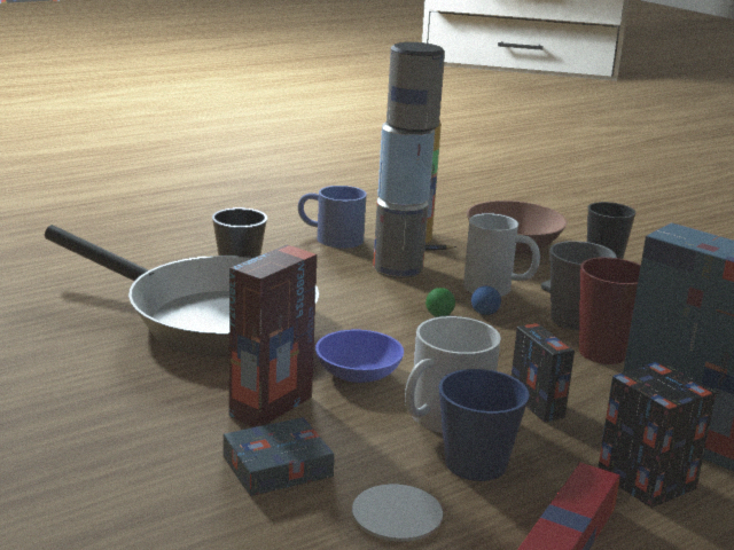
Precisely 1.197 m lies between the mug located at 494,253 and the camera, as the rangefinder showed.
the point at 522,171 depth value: 1.67 m.
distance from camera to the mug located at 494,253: 1.197 m.
